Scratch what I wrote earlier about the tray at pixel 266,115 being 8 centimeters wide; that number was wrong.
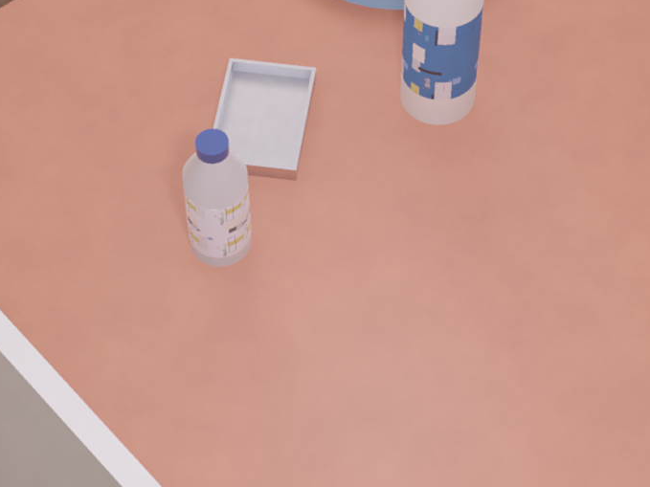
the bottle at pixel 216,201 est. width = 6 centimeters
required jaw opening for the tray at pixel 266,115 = 9 centimeters
